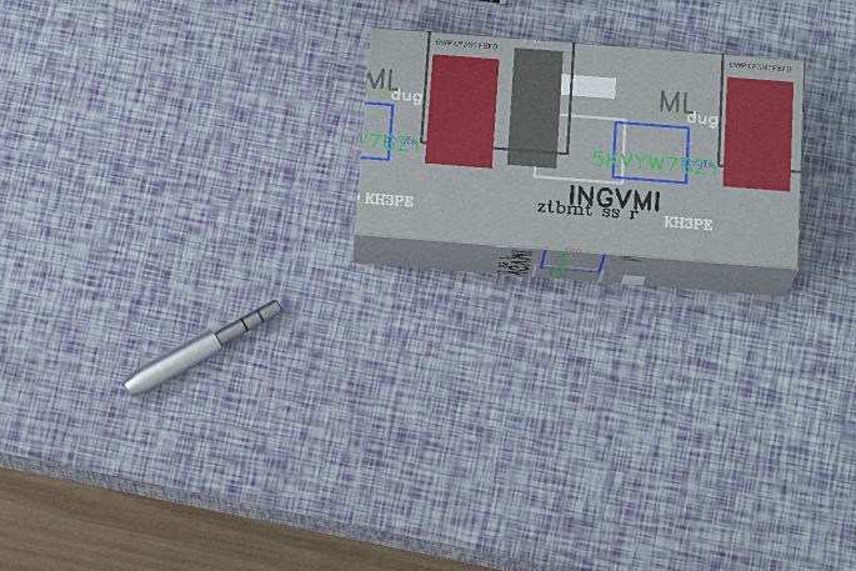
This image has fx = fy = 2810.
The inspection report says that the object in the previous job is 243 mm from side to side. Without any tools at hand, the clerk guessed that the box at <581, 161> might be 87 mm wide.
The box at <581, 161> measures 97 mm across.
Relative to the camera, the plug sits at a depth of 1145 mm.
